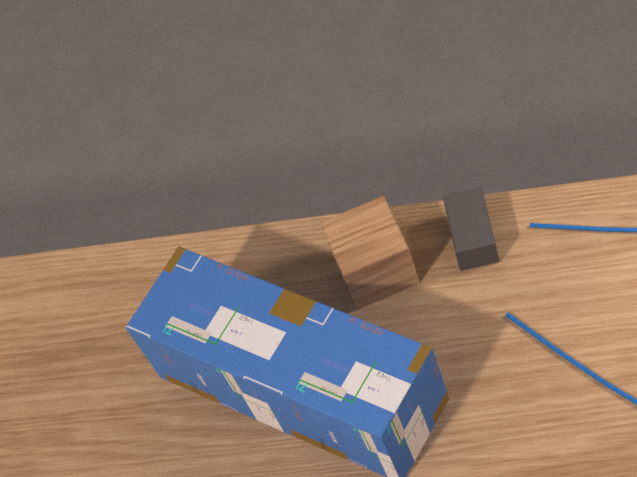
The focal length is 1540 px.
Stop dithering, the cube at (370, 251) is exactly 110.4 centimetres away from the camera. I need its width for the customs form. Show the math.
Depth = 110.4 cm (from the question)
Endpoints: (337, 266), (403, 238)
Size in pixels = sqrt((403 - 337)^2 + (266 - 238)^2) = 72 px
Real size = depth * size in pixels / focal length = 110.4 * 72 / 1540 = 5.2 cm
